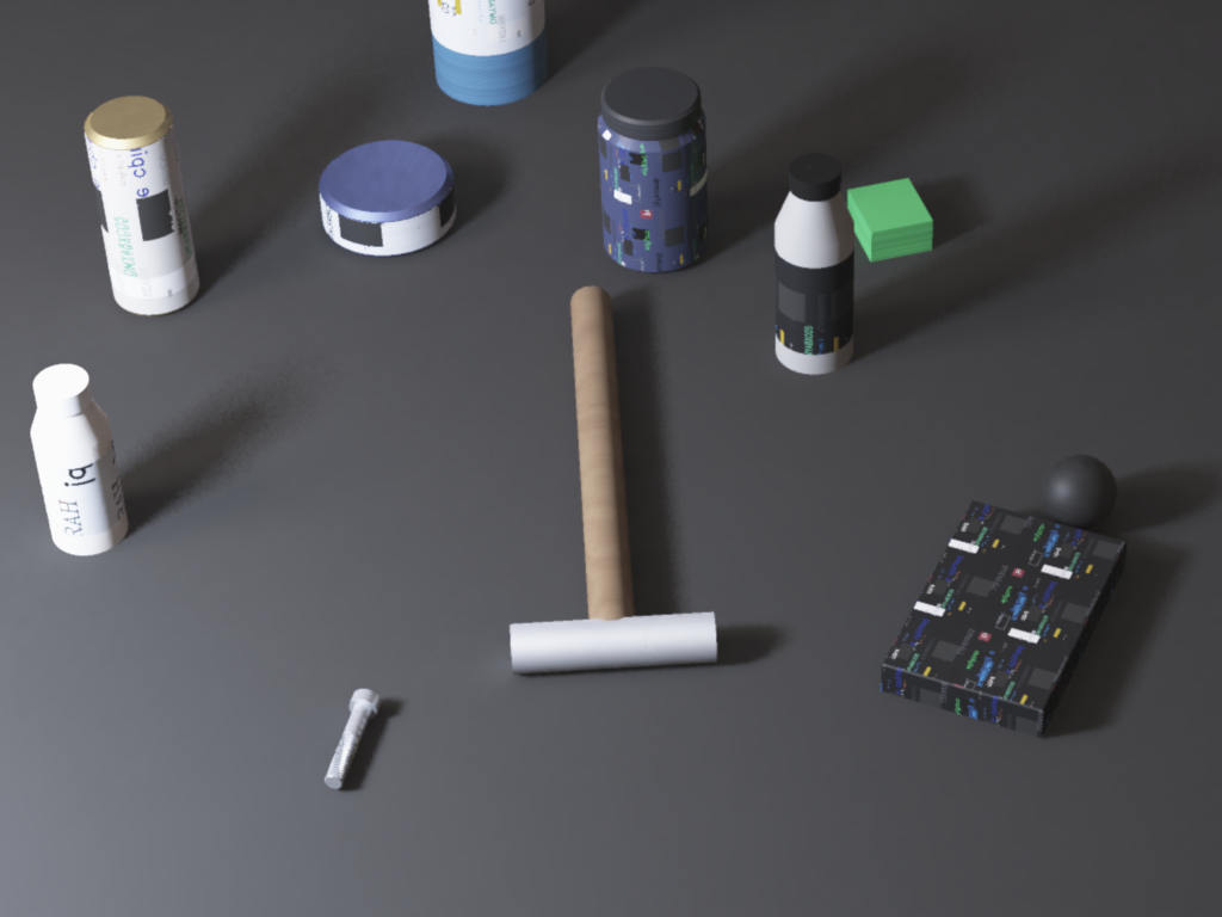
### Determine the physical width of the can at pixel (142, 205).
approx. 0.05 meters

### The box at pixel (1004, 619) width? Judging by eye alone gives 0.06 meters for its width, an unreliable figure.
approx. 0.09 meters

